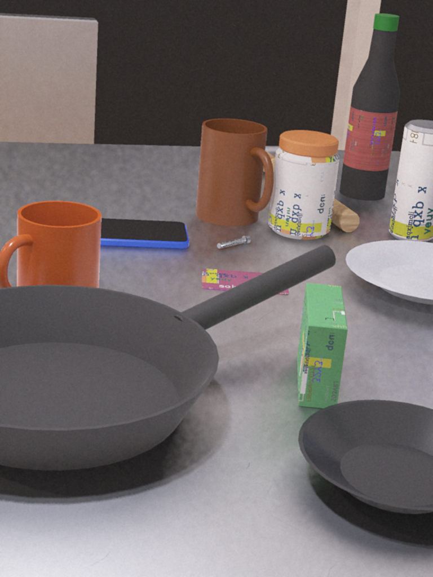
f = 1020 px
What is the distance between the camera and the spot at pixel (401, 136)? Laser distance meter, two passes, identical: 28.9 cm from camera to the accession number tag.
427.3 cm
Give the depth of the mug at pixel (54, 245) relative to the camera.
88.1 cm
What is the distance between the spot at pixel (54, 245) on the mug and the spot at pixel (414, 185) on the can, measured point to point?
45.9 cm
